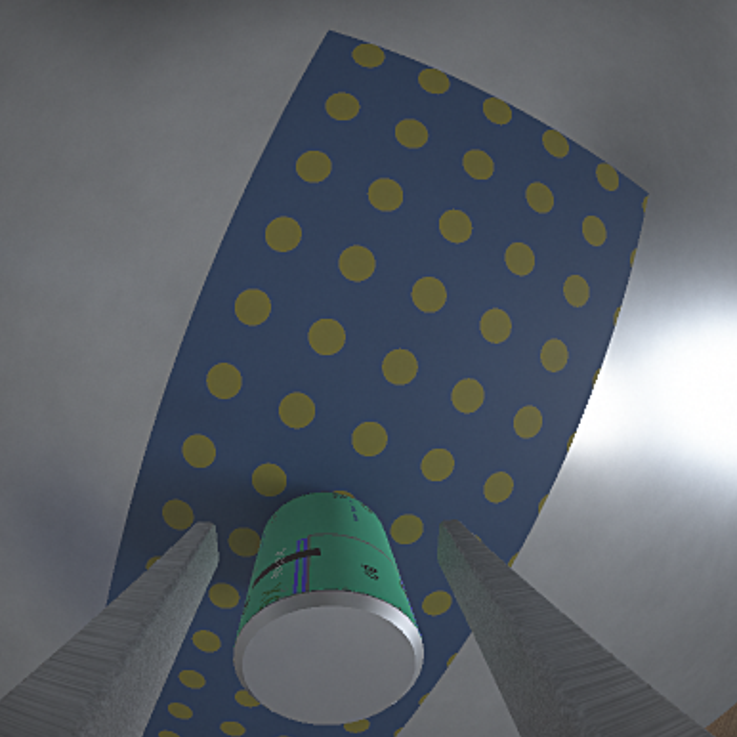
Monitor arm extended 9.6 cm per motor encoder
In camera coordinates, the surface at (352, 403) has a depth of 24.3 cm.
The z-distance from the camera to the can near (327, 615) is 13.6 cm.
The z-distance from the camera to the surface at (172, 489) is 23.5 cm.
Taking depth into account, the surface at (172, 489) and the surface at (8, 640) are 23.3 cm apart.
